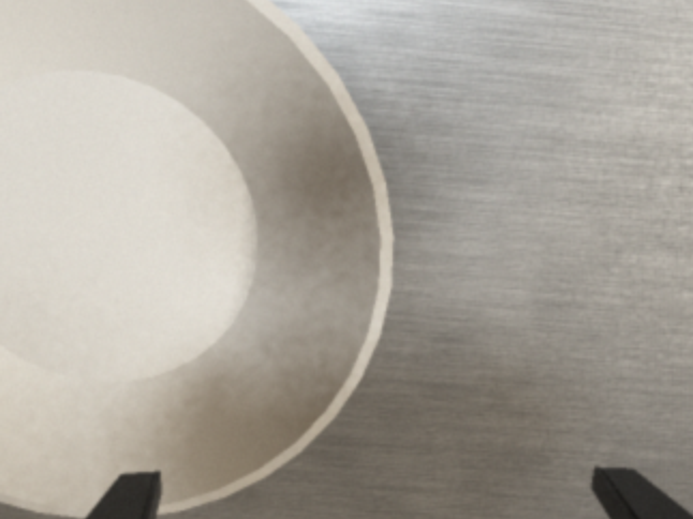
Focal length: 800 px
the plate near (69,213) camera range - 20.4 cm.
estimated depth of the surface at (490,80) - 20.2 cm.
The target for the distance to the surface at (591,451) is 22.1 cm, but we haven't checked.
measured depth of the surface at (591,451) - 24.3 cm.
